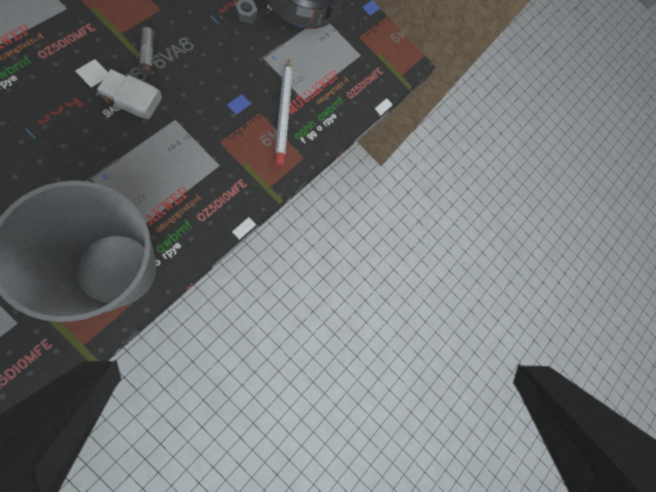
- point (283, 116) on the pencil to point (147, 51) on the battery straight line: 13.6 centimetres
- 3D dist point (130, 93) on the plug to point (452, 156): 107 centimetres
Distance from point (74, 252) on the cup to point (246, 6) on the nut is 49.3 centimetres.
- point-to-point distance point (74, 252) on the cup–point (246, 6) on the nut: 49.3 centimetres
